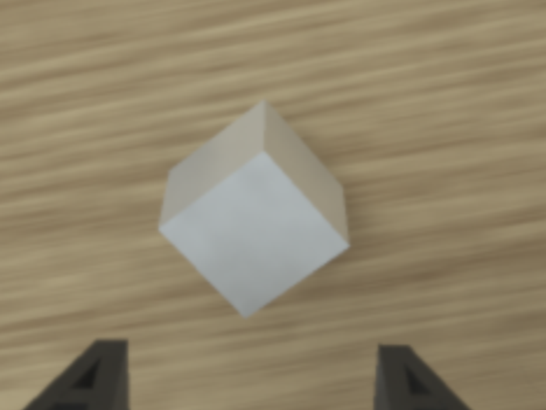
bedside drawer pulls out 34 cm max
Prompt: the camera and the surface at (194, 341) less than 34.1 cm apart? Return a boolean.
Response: True

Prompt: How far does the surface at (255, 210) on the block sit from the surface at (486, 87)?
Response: ~5 cm

